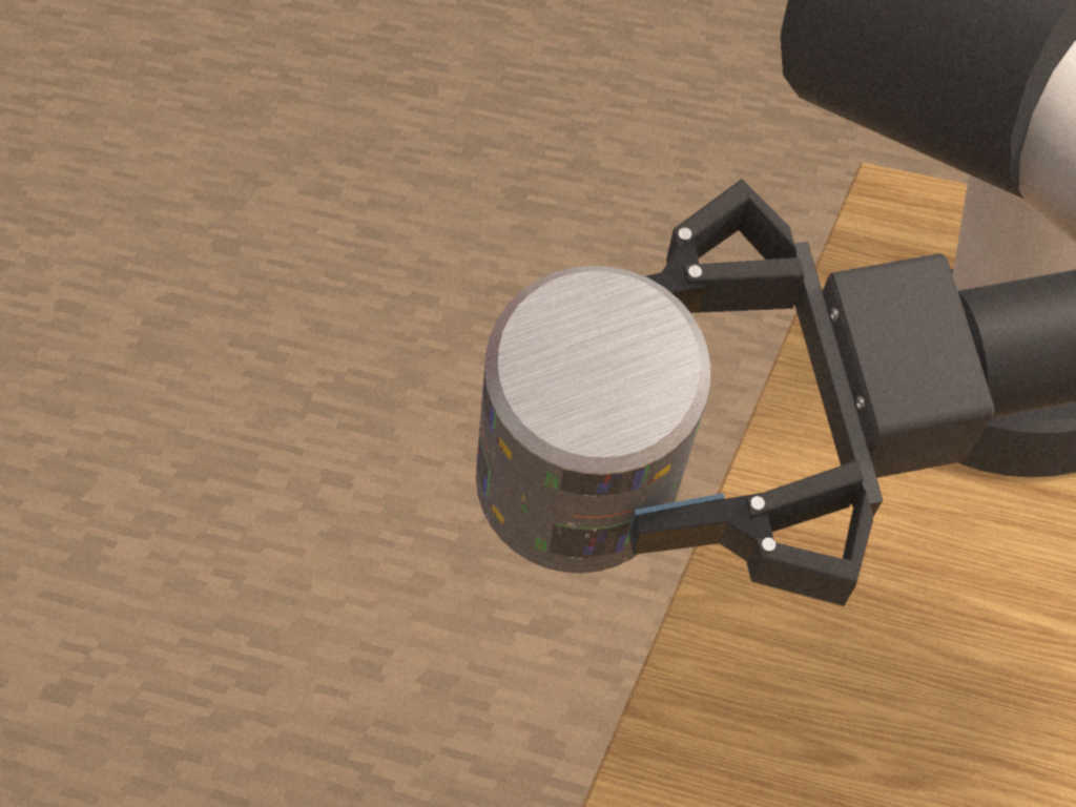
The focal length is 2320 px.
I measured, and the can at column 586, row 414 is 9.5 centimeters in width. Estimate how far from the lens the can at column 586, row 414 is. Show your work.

Physical size ≈ 9.5 cm (from the question)
Edges: (481, 410), (697, 428)
Size in the image = sqrt((697 - 481)^2 + (428 - 410)^2) = 217 px
Distance from the camera = focal length * physical size / size in the image = 2320 * 9.5 / 217 = 101.6 cm
